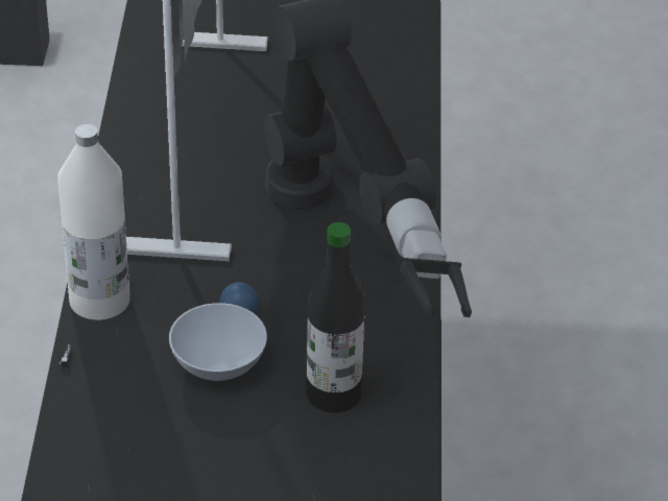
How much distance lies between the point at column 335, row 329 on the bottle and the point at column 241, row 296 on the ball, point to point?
Approx. 0.24m
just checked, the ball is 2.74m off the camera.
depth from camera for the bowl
Approx. 2.74m
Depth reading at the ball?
2.74m
